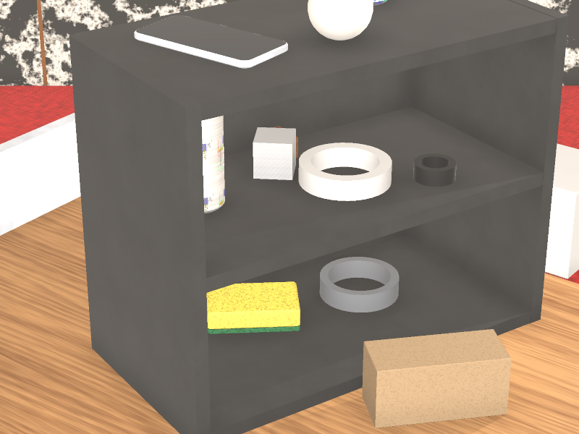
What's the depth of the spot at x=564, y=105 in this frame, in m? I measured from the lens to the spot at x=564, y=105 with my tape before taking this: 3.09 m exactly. Along the camera's viewing axis, the spot at x=564, y=105 is 3.09 m out.
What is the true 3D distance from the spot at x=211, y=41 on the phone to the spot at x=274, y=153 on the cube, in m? Measured point to point, the spot at x=211, y=41 on the phone and the spot at x=274, y=153 on the cube are 0.14 m apart.
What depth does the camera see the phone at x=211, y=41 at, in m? Relative to the camera, the phone at x=211, y=41 sits at a depth of 1.08 m.
